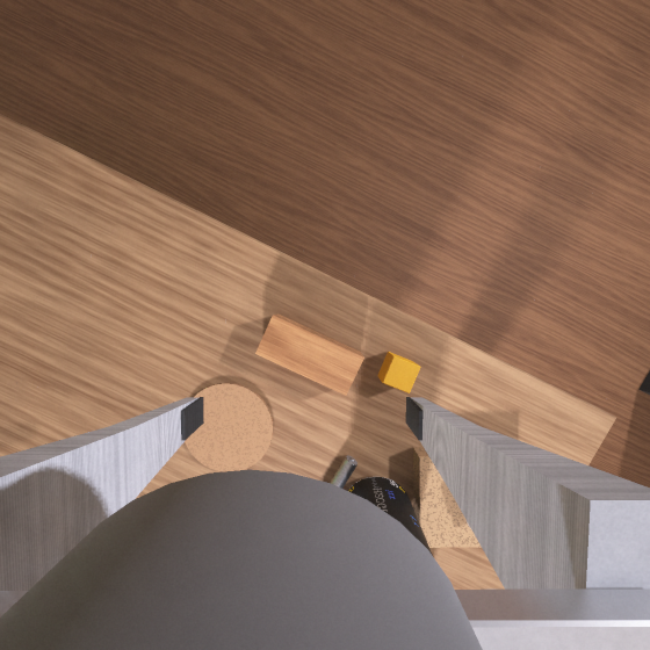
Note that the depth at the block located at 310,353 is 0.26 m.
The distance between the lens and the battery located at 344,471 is 0.285 m.
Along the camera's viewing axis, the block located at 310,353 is 0.26 m out.
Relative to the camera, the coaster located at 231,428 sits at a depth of 0.294 m.
